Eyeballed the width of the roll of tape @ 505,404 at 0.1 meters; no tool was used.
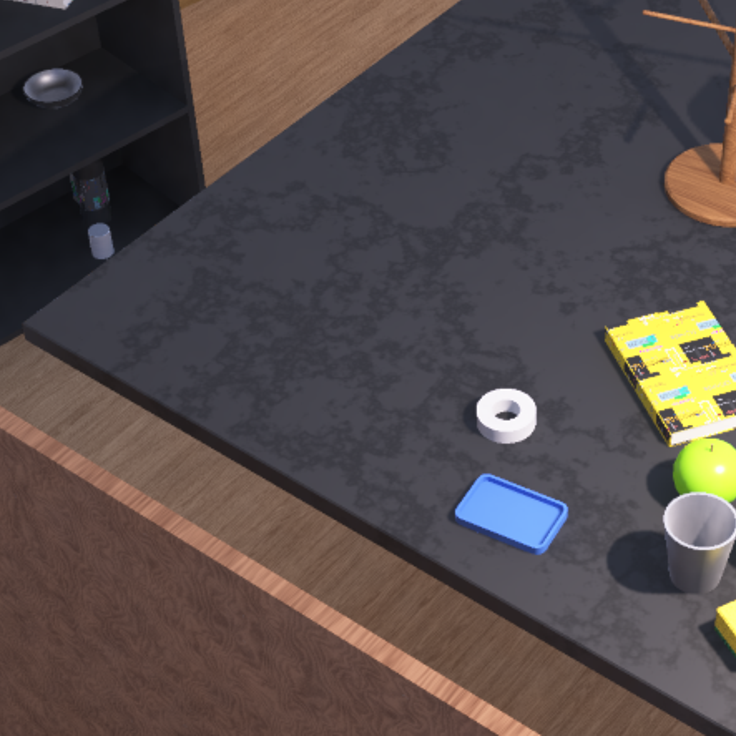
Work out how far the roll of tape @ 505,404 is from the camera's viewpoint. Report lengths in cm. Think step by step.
True size: about 6.2 cm
Endpoints: (477, 416), (534, 416)
Size in pixels = 534 - 477 = 57 px
Focal length: about 1790 px
Distance from the camera = focal length * true size / size in pixels = 1790 * 6.2 / 57 = 194.7 cm
